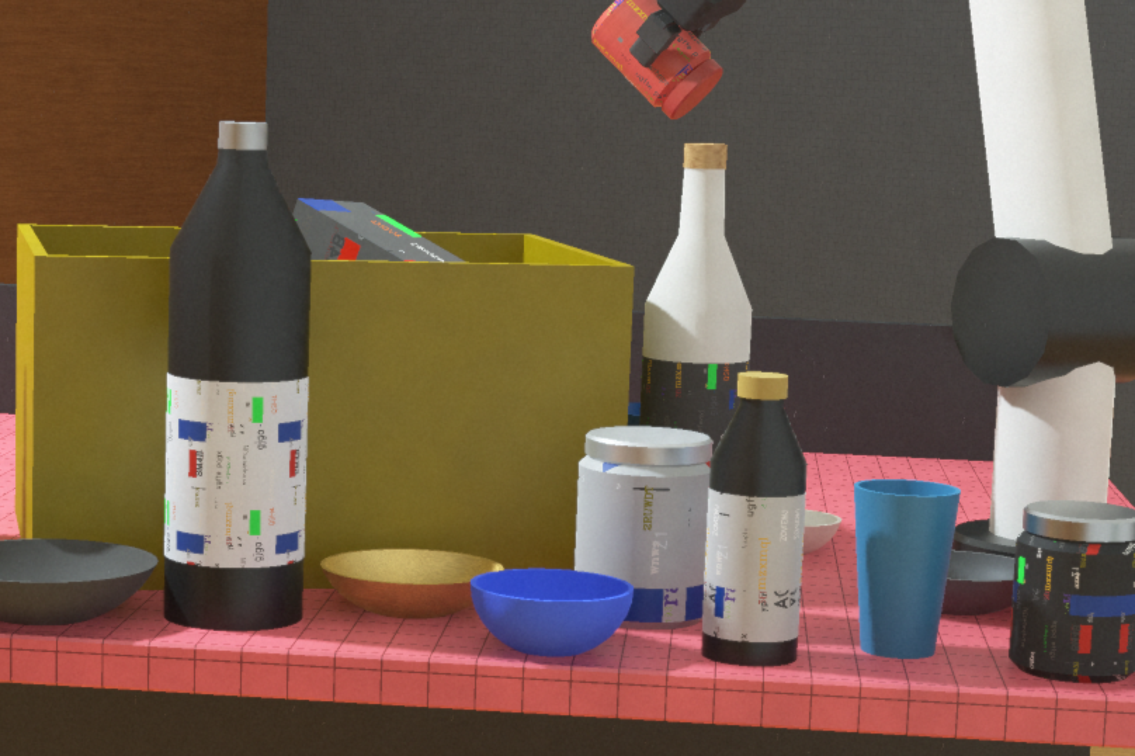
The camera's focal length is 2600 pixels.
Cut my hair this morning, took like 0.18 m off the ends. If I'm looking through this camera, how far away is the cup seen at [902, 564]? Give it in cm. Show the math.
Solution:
Physical size ≈ 5.4 cm
Edge pixels: (857, 569), (947, 569)
Size in pixels = 947 - 857 = 90 px
Depth = focal length × physical size / size in pixels = 2600 × 5.4 / 90 = 156.0 cm
